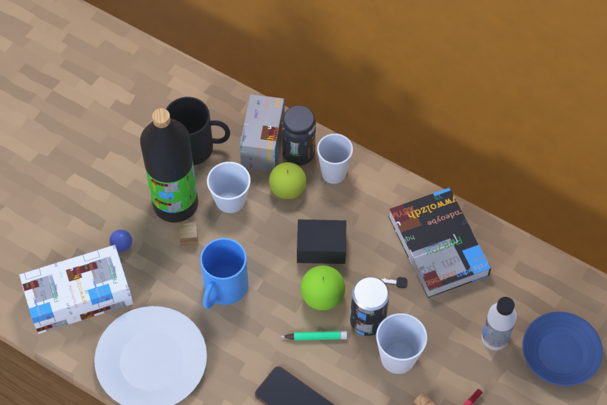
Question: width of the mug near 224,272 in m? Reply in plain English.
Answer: Close to 0.08m.

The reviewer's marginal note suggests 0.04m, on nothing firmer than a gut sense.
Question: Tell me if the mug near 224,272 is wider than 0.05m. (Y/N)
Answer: Y

